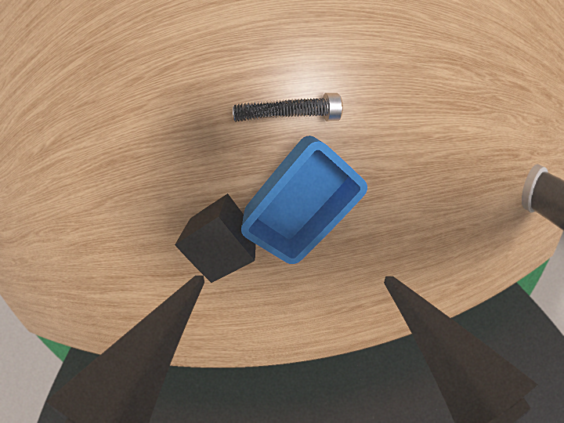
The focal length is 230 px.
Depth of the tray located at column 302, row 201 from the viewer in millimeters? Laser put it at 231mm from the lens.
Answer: 231
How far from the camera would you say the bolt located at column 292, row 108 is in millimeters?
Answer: 177
